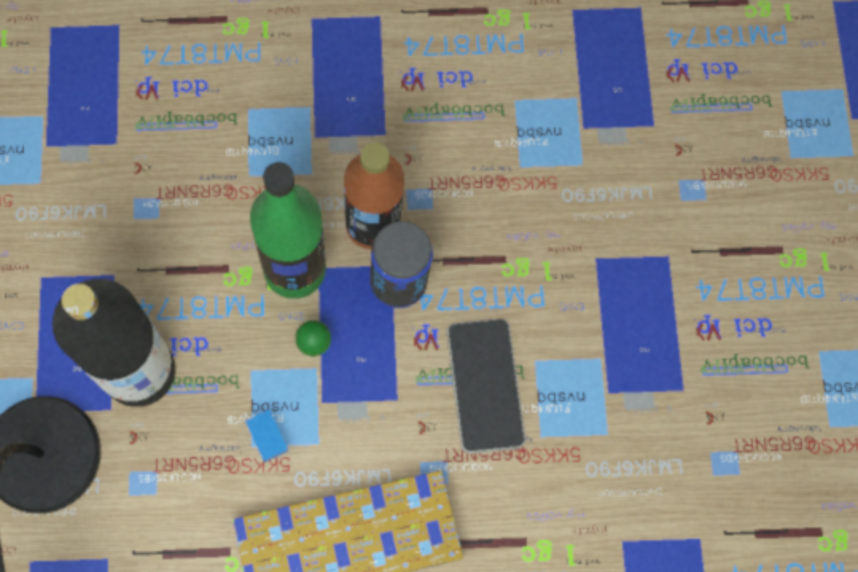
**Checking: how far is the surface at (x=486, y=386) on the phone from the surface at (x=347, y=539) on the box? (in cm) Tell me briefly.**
That's roughly 24 cm.

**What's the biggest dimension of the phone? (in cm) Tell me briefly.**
It comes to about 15 cm.

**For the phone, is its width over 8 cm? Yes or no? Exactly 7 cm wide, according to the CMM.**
no

